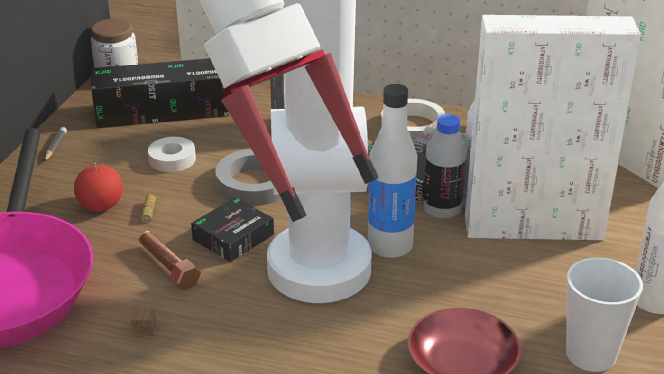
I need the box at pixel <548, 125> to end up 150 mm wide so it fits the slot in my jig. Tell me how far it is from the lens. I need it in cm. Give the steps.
Real size ≈ 18.6 cm
Endpoints: (473, 120), (622, 133)
Size in pixels = √((622 − 473)² + (133 − 120)²) = 150 px
Focal length ≈ 1060 px
Distance from the camera = focal length × real size ÷ size in pixels = 1060 × 18.6 ÷ 150 = 131.4 cm
